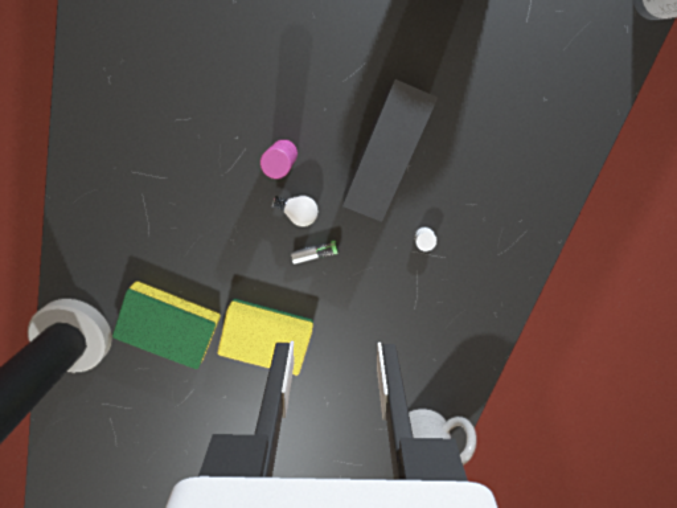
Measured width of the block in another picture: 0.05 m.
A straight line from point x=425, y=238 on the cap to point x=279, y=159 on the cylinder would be 0.18 m long.
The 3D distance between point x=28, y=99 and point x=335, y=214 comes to 1.27 m.
